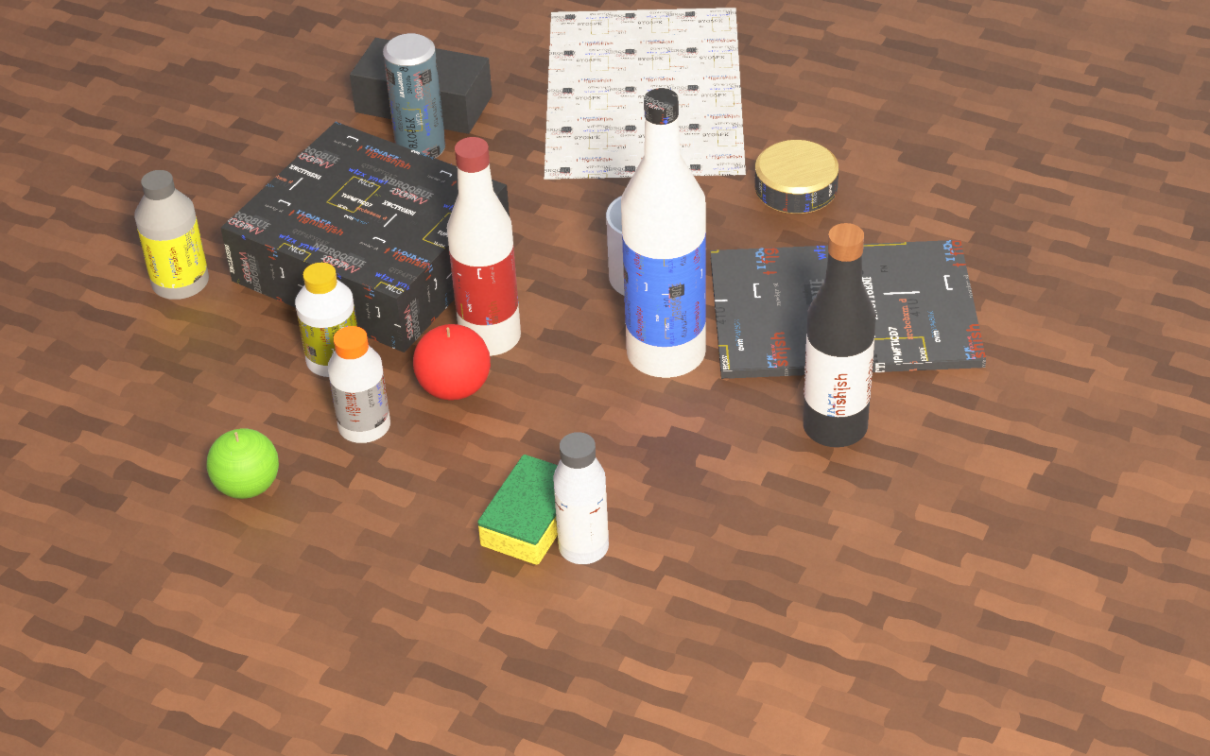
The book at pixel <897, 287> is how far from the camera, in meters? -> 2.12
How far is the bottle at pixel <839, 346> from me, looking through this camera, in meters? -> 1.9
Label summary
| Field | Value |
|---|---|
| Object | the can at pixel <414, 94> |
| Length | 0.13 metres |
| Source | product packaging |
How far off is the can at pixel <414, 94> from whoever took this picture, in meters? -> 2.3
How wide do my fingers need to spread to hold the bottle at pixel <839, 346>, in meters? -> 0.06
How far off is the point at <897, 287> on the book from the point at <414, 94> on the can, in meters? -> 0.55
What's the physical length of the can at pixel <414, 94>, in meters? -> 0.13
